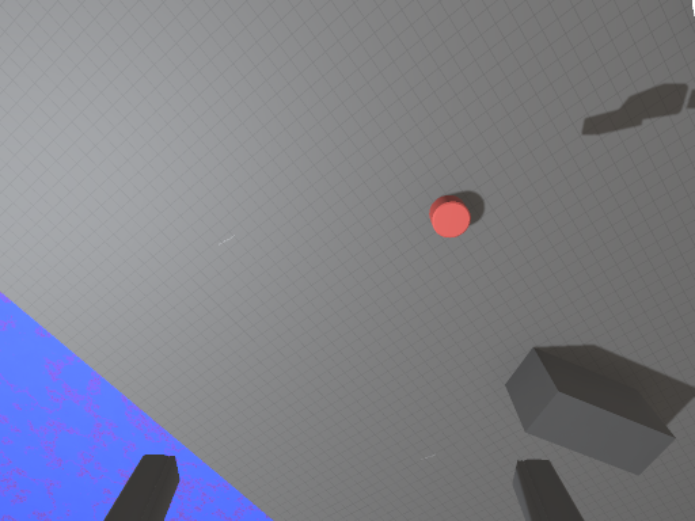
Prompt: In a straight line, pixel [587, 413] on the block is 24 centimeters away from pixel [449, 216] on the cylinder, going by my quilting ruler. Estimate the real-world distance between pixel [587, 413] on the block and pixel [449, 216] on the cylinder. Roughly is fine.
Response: 24 centimeters

